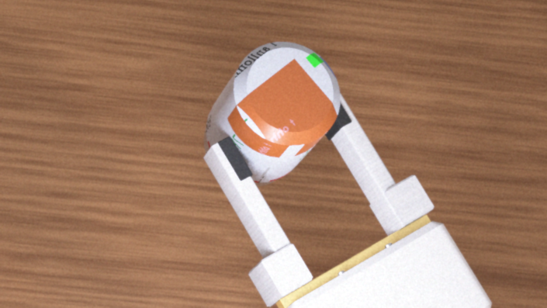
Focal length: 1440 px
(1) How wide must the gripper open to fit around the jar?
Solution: 0.06 metres.
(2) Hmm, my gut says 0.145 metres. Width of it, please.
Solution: 0.06 metres.
